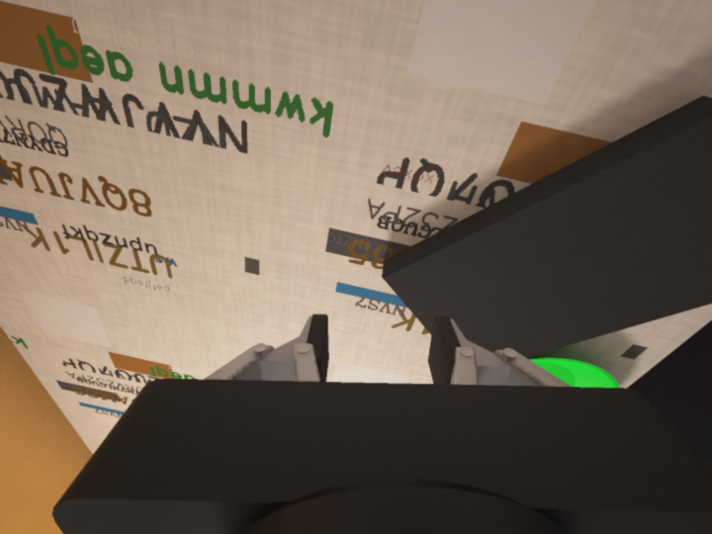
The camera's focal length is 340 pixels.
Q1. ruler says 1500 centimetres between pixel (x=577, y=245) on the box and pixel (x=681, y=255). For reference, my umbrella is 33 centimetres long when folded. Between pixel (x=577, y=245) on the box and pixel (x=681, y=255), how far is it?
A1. That 1500 centimetres doesn't fit this picture. I'd estimate 6.8 centimetres.

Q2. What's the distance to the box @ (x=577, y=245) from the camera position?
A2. 23.5 centimetres

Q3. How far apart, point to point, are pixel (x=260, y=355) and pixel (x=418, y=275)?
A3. 17.5 centimetres

